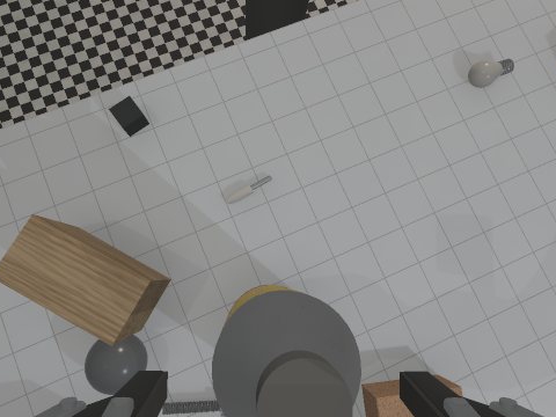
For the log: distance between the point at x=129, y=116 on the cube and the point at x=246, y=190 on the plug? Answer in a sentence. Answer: The distance is about 104mm.
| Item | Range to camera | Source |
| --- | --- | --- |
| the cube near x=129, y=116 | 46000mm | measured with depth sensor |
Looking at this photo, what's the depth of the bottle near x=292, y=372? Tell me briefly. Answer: Maybe 122mm.
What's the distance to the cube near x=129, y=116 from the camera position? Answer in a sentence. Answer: It looks closer to 290mm, so I'd double-check that 46000mm.
